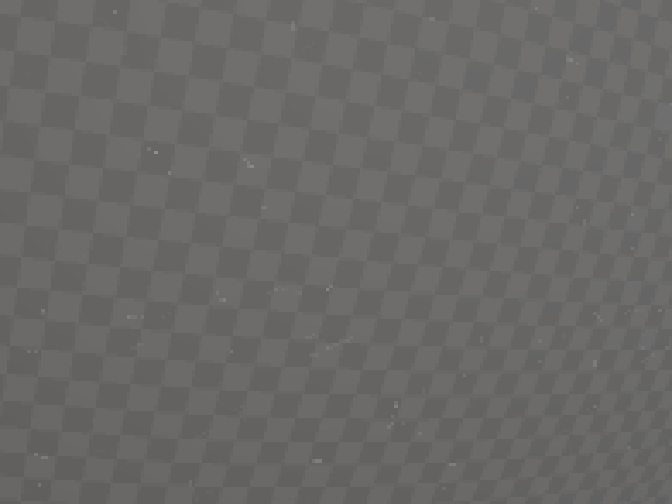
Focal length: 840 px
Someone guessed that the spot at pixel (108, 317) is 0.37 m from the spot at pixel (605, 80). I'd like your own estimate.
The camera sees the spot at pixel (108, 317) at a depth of 0.37 m.
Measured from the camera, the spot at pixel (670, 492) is 0.59 m away.
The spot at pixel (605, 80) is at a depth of 0.43 m.
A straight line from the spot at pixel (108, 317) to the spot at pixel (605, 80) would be 0.28 m long.
